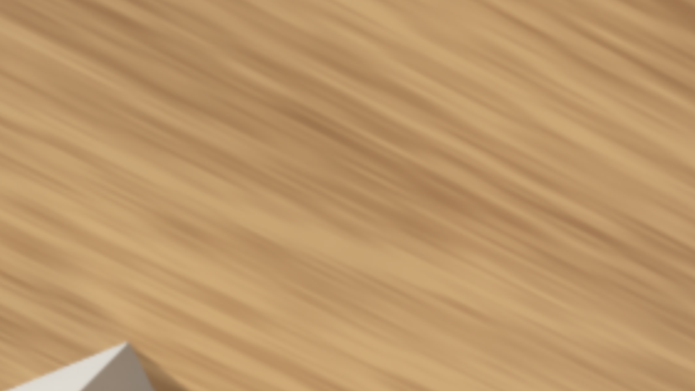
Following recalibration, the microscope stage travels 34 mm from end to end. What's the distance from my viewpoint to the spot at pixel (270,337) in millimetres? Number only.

179

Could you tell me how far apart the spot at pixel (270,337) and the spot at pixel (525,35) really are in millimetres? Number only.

69

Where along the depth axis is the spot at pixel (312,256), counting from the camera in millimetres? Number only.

175

